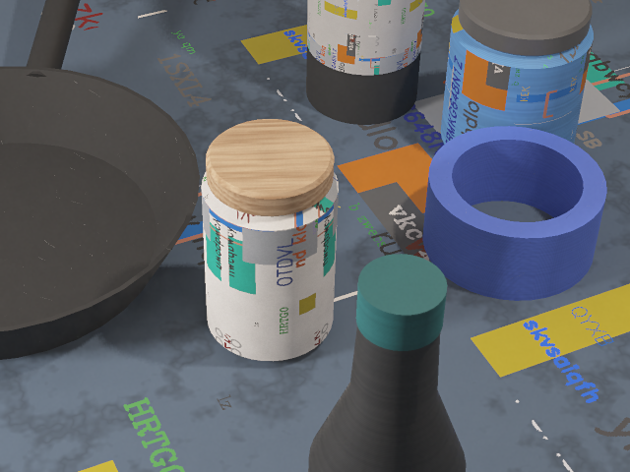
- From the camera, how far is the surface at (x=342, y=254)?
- 81.9 centimetres
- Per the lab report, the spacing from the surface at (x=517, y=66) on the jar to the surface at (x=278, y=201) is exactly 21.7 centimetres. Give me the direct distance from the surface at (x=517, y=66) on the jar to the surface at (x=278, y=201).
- 21.7 centimetres
